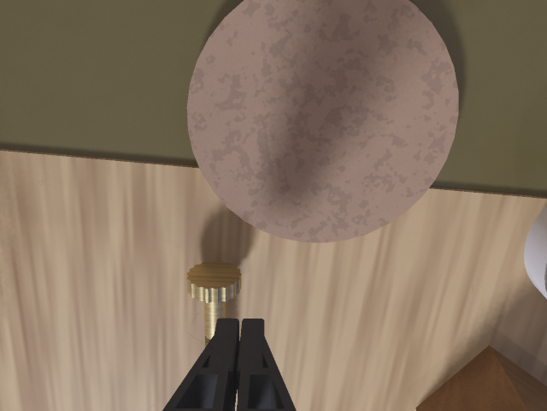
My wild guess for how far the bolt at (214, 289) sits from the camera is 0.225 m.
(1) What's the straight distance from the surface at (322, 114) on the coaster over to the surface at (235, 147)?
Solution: Close to 0.03 m.
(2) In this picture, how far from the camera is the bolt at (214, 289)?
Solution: I'd estimate 0.158 m.
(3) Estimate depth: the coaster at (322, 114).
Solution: I'd estimate 0.149 m.
